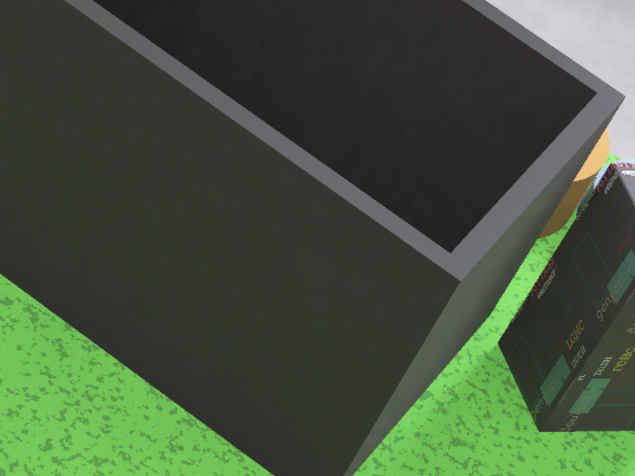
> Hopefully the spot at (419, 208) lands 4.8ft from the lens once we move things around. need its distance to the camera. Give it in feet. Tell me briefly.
Looks like 4.6ft.
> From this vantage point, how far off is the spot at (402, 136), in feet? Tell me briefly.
4.5ft or so.
